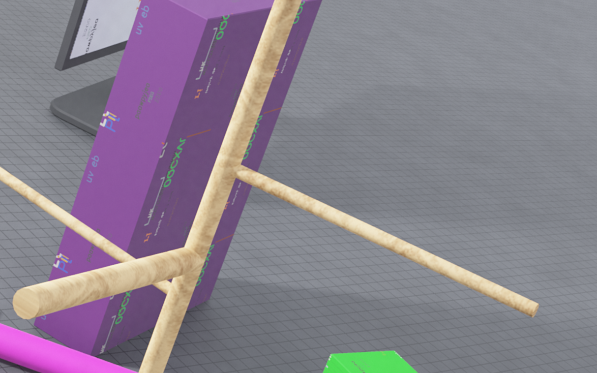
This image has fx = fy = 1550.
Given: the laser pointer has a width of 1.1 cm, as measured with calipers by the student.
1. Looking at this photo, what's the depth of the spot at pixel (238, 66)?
122 cm.
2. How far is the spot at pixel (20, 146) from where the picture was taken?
156.8 cm.
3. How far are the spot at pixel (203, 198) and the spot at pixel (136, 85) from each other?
53 cm.
